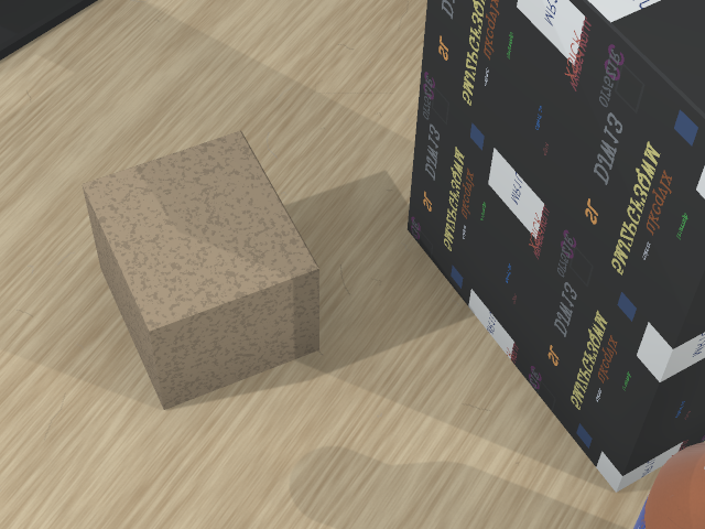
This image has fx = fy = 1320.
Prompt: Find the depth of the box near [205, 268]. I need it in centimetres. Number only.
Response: 54.4

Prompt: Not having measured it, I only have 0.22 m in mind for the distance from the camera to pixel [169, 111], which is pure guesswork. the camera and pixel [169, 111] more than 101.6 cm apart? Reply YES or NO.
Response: NO

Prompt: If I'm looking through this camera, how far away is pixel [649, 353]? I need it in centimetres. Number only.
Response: 48.4

